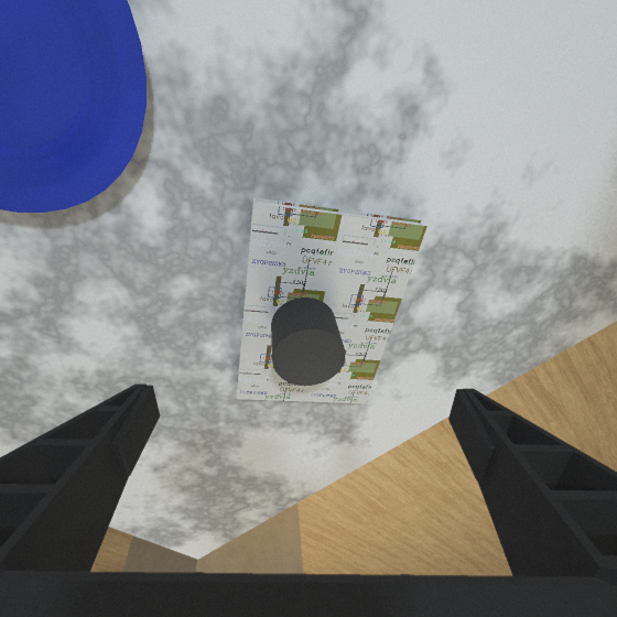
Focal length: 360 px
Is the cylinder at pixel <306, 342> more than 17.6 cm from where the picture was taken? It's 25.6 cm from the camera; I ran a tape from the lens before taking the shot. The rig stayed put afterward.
Yes
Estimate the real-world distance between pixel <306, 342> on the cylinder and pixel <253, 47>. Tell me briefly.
It comes to 18.3 cm.
